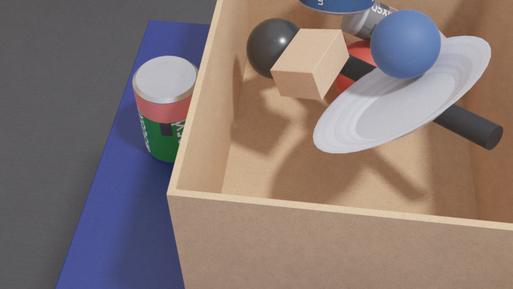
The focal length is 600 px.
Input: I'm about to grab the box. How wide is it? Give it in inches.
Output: roughly 2.3 inches
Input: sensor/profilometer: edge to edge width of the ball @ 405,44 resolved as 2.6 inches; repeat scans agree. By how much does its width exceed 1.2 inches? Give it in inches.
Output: 1.4 inches
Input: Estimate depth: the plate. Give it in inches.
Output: roughly 22.8 inches
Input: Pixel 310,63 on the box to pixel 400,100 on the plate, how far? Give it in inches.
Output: roughly 3.7 inches
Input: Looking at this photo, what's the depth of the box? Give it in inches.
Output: roughly 22.7 inches
